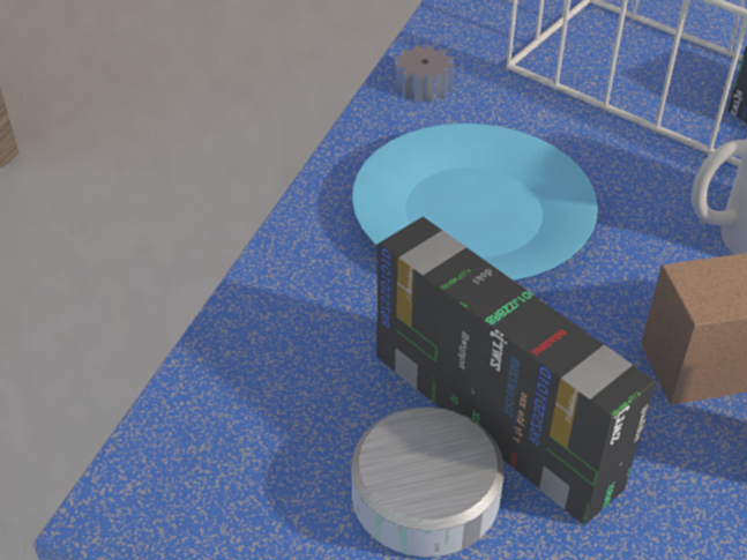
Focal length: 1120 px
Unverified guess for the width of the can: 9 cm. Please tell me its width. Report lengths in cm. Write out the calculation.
Depth ~ 61.3 cm
Edges: (352, 482), (501, 482)
Apparent span = 501 - 352 = 149 px
True span = depth * apparent span / focal length = 61.3 * 149 / 1120 = 8.2 cm
